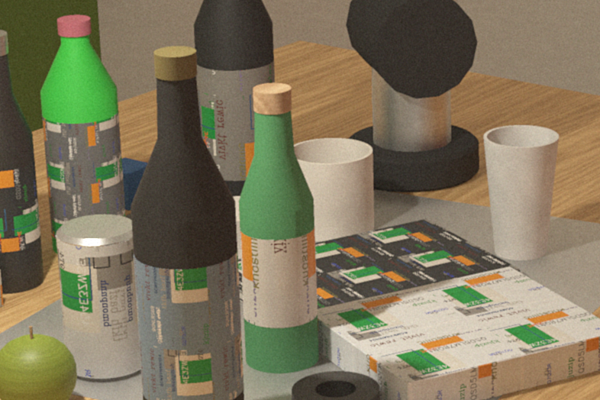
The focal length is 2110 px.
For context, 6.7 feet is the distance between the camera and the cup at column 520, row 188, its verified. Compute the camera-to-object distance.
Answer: 6.7 feet
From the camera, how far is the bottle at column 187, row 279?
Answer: 5.3 feet
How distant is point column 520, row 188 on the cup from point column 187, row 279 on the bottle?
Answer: 1.7 feet
